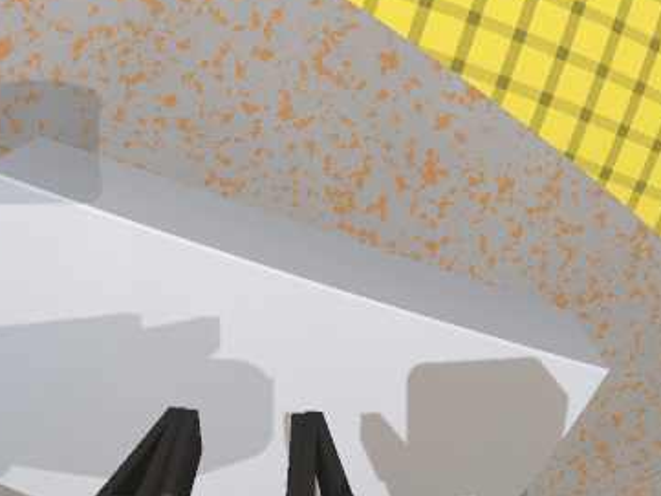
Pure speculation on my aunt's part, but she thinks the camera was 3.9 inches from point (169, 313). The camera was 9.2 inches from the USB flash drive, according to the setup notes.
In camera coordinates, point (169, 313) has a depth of 5.3 inches.
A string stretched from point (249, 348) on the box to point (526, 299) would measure 3.2 inches.
